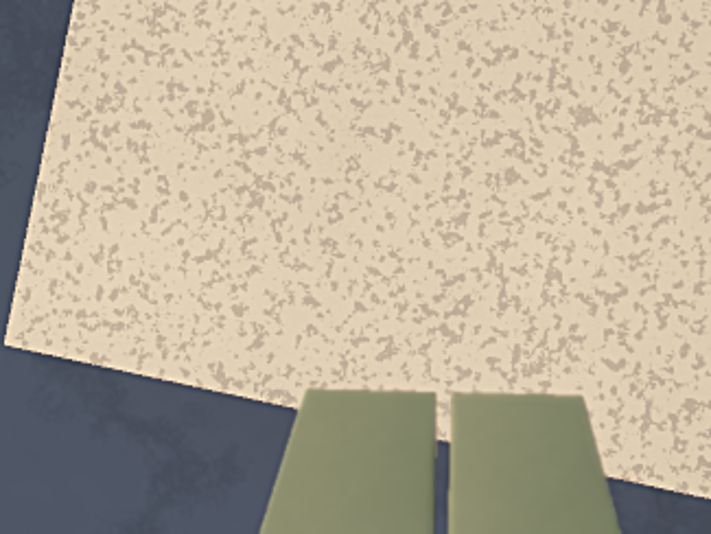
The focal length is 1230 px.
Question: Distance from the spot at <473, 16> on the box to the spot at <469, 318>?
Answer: Measured in 3D, the distance from the spot at <473, 16> on the box to the spot at <469, 318> is 6.3 cm.

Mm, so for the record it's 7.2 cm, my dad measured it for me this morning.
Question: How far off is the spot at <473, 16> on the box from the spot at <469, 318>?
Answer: As the crow flies, the spot at <473, 16> on the box to the spot at <469, 318> is 7.2 cm.

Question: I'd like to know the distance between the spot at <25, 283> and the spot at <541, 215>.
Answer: Straight-line distance, the spot at <25, 283> to the spot at <541, 215>: 12.9 cm.

